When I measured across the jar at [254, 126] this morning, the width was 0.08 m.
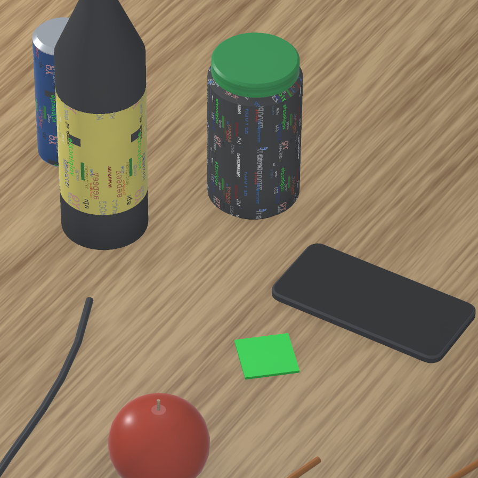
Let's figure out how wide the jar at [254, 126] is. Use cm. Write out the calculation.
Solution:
Physical size ≈ 8.0 cm, as given
There's nothing to calculate: the width is 8.0 cm.
